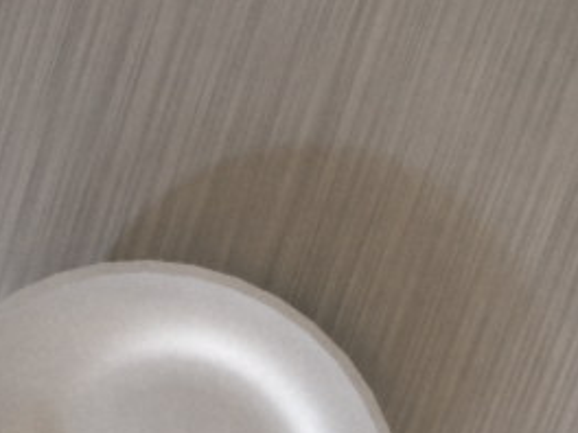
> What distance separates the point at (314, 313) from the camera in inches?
approximately 9.2 in
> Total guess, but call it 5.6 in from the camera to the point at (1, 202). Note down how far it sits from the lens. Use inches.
approximately 9.6 in
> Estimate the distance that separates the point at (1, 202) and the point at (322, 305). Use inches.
approximately 3.5 in
